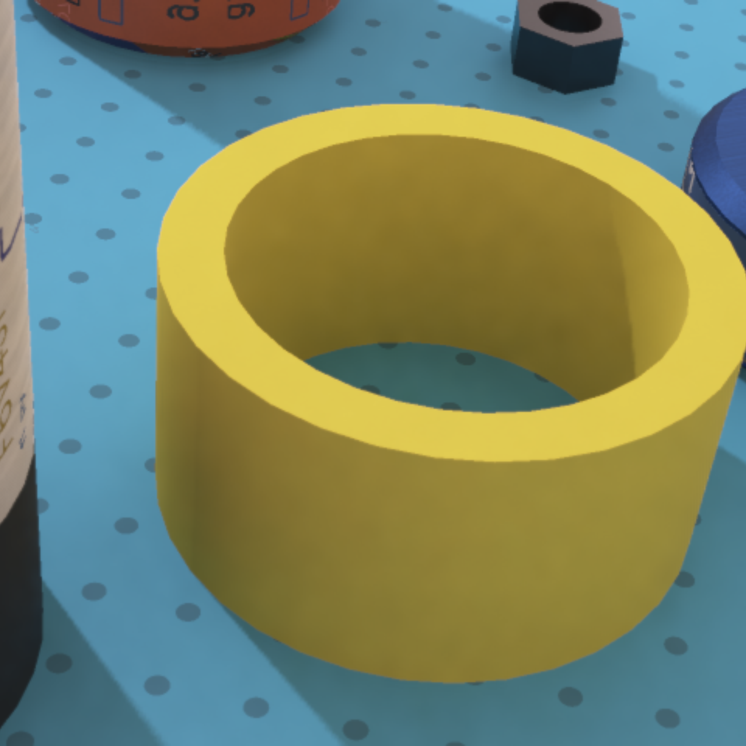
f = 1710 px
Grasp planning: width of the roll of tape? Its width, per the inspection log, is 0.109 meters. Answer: 0.109 meters
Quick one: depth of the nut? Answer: 0.489 meters
